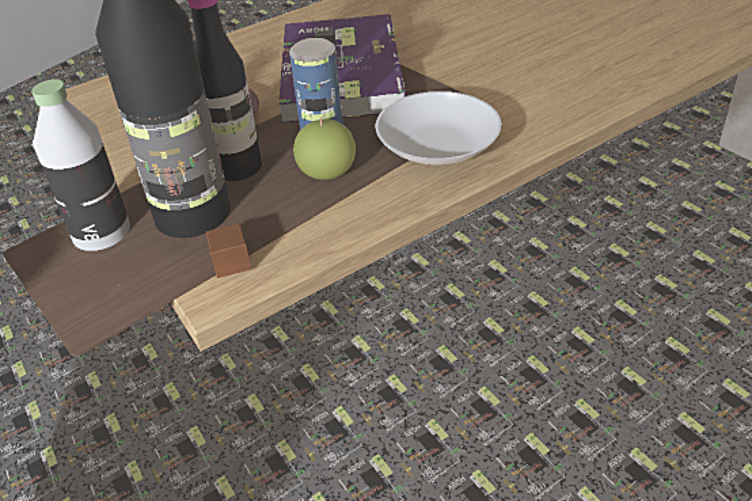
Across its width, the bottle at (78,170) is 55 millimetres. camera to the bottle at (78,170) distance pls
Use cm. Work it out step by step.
Real size = 5.5 cm (from the question)
Endpoints: (47, 176), (104, 152)
Size in the image = √((104 - 47)² + (176 - 152)²) = 62 px
Focal length ≈ 730 px
Depth = focal length × real size / size in the image = 730 × 5.5 / 62 = 64.8 cm
